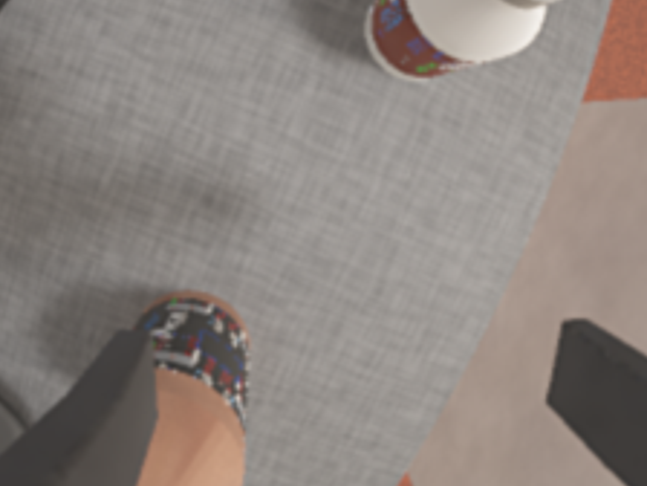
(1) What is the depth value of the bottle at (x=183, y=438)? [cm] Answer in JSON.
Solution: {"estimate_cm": 16}
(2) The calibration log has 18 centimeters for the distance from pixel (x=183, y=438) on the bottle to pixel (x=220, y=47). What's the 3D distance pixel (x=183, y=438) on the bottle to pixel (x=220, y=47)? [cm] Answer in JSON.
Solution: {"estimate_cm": 18}
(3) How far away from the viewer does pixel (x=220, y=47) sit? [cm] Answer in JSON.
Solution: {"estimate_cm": 24}
